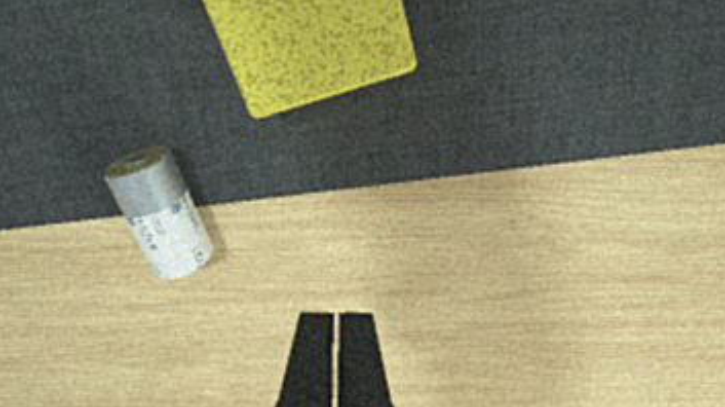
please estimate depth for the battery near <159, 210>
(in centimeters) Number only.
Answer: 24.6
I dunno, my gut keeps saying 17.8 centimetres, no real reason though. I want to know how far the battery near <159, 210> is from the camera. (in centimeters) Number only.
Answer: 24.6
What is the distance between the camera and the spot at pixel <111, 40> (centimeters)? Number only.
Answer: 23.6
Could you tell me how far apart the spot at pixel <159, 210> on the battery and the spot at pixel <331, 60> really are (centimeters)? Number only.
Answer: 11.2
